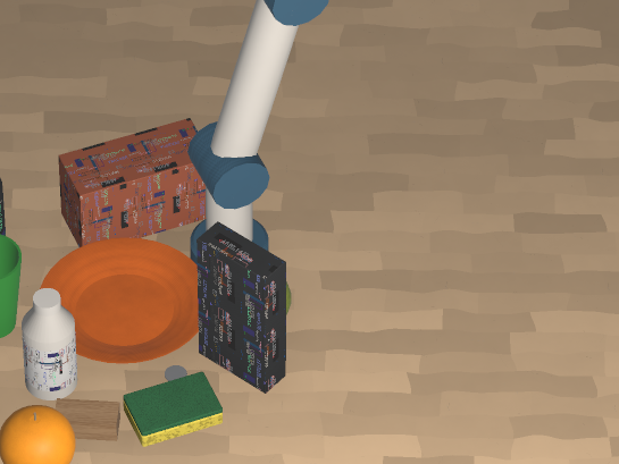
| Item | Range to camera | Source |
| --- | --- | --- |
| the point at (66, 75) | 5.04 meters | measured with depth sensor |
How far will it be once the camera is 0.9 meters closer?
It works out to 4.14 meters.
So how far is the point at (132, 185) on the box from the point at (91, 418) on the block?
From the point at (132, 185) on the box to the point at (91, 418) on the block it is 0.3 meters.
